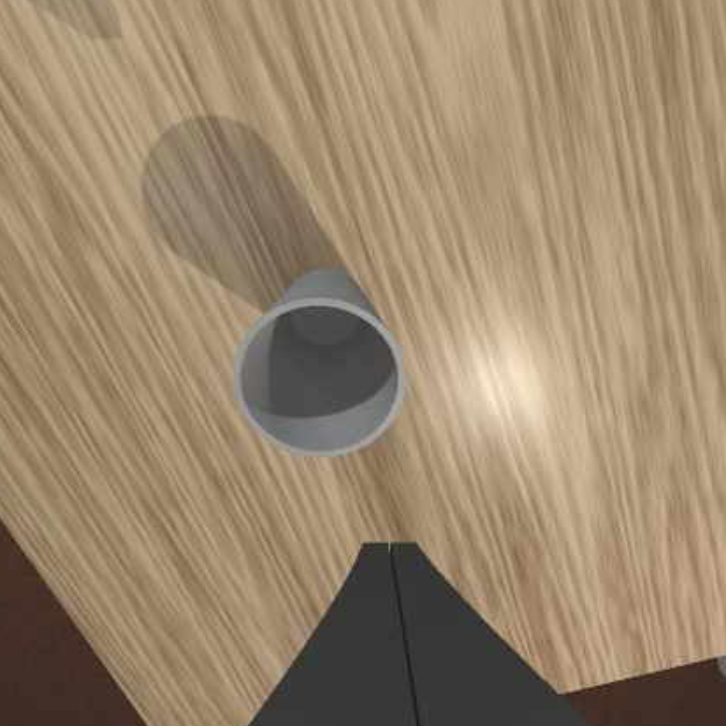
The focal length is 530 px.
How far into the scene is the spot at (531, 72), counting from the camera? Approx. 274 millimetres
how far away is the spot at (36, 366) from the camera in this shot Approx. 319 millimetres
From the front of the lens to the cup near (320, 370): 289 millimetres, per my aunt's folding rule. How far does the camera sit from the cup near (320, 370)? 289 millimetres
